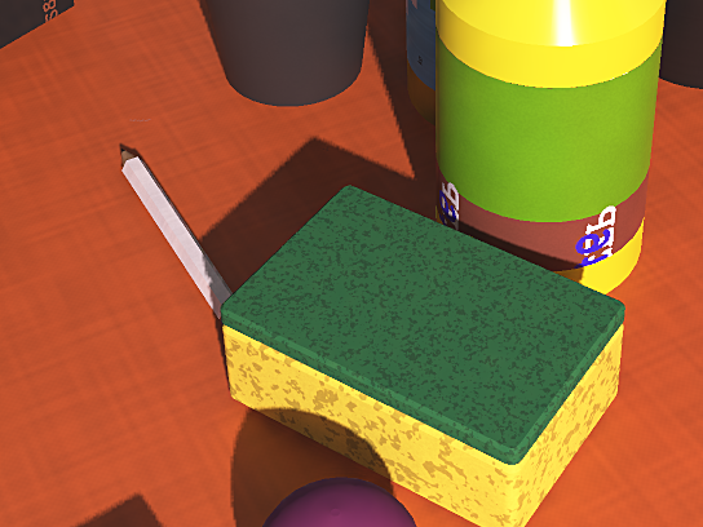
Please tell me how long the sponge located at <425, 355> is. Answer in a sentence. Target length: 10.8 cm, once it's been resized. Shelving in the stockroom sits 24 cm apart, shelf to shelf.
That's around 9.6 cm.
